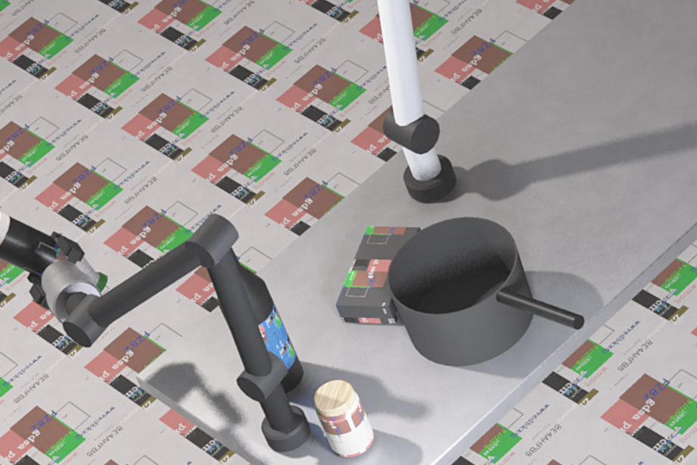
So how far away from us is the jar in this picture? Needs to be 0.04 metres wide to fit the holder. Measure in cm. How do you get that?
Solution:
True span ≈ 6.4 cm
Edges: (322, 427), (363, 409)
Span in the image = √((363 − 322)² + (427 − 409)²) = 45 px
Focal length ≈ 3040 px
Distance = focal length × true span / span in the image = 3040 × 6.4 / 45 = 432.4 cm
